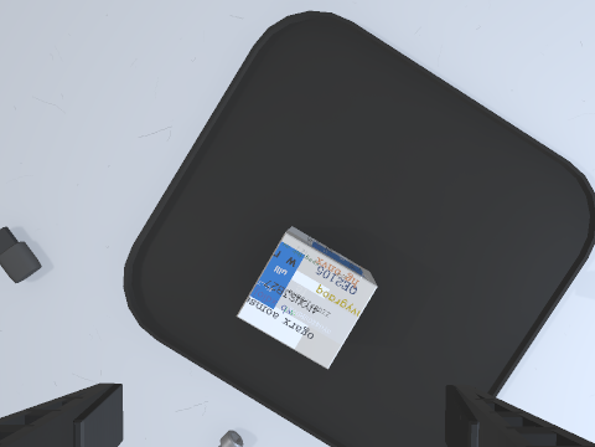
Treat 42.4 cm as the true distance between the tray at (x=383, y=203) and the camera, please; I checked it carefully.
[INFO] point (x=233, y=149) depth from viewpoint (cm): 42.9
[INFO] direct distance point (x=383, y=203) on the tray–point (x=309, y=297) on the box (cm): 11.4
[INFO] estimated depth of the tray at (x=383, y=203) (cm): 42.4
